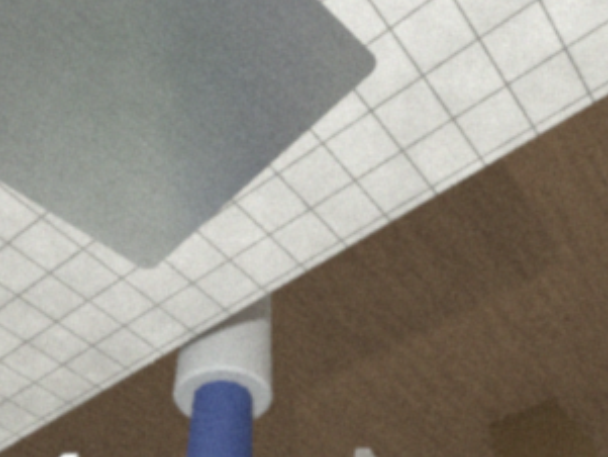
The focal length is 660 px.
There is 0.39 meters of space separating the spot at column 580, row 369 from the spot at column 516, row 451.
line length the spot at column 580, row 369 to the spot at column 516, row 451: 0.39 meters
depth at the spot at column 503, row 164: 1.84 meters
